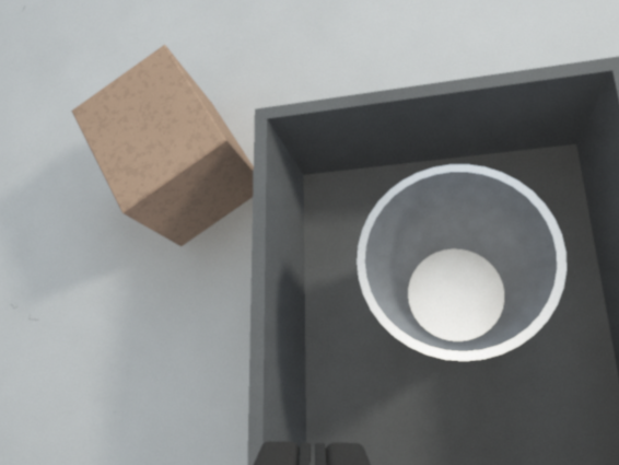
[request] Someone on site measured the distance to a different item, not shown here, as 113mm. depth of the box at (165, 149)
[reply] 266mm
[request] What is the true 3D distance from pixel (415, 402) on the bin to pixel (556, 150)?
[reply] 148mm
